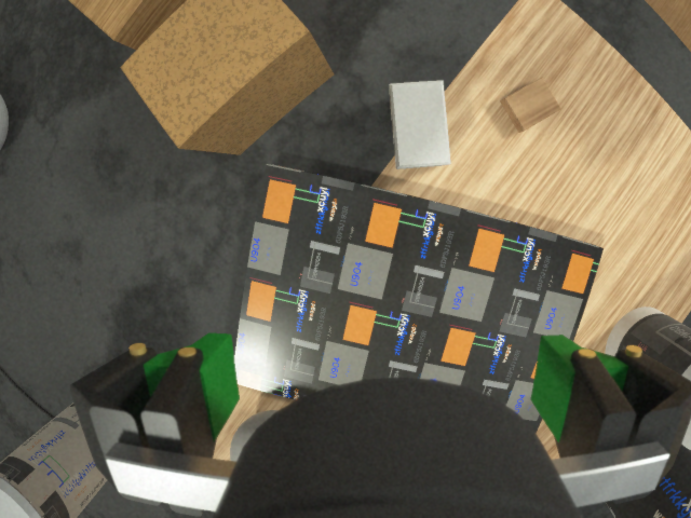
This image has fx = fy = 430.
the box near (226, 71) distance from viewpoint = 6 inches
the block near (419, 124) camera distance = 7.4 inches
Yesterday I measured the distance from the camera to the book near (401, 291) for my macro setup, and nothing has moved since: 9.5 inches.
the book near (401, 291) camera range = 9.5 inches
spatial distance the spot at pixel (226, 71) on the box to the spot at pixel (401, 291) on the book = 5.9 inches
